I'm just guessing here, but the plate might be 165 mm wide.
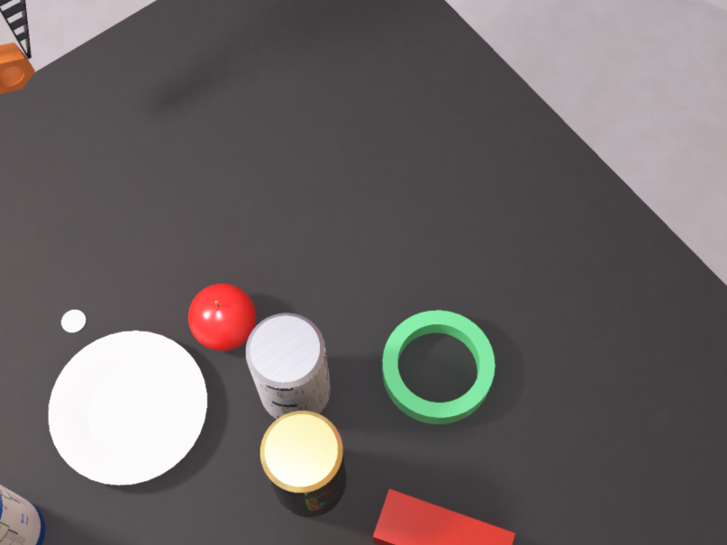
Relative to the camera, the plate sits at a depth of 939 mm.
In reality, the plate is 143 mm wide.
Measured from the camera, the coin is 976 mm away.
